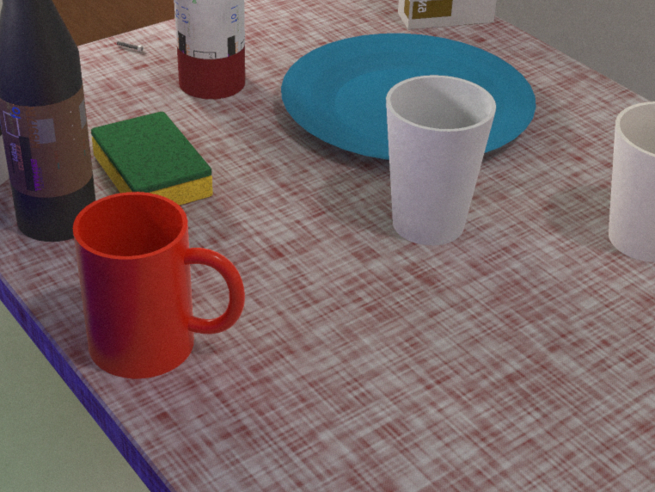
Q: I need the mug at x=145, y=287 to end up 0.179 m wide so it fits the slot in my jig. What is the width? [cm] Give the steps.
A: Depth ≈ 71.6 cm
Edge pixels: (81, 292), (238, 271)
Size in pixels = √((238 - 81)² + (292 - 271)²) = 158 px
Focal length ≈ 1160 px
Physical size = depth × size in pixels / focal length = 71.6 × 158 / 1160 = 9.8 cm
